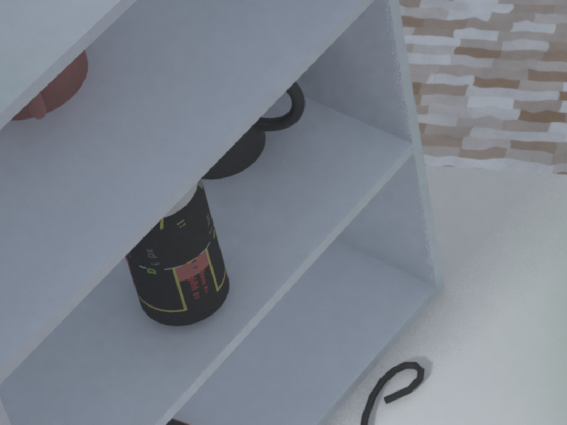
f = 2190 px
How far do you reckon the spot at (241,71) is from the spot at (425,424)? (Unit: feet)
About 1.1 feet.
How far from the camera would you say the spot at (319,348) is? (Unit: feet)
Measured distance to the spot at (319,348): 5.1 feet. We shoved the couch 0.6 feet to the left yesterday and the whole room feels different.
5.1 feet.
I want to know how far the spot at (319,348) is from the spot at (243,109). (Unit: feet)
About 1 foot.
